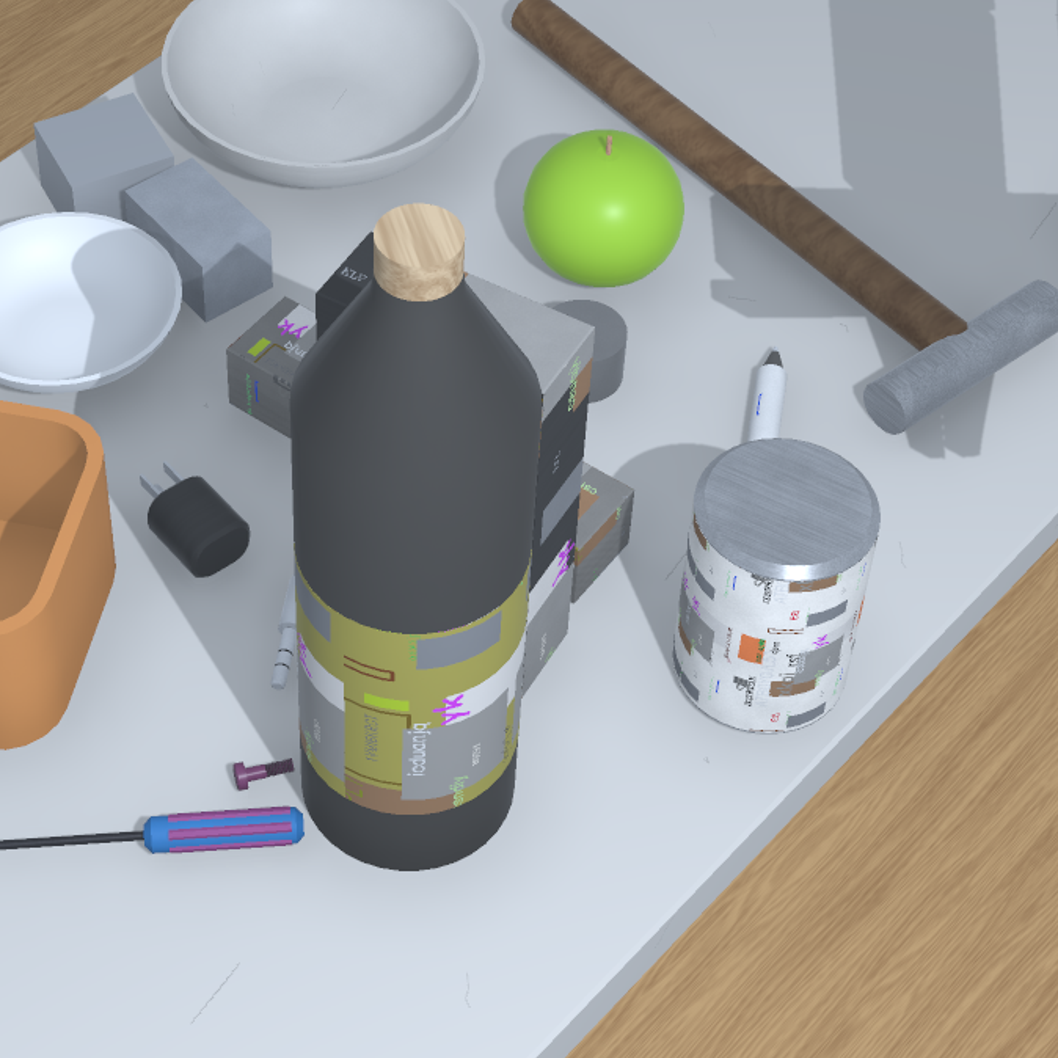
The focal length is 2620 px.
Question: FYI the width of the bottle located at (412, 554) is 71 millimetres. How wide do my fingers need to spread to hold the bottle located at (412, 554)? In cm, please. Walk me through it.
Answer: Real size ~ 7.1 cm, as given
There's nothing to calculate: the width is 7.1 cm.
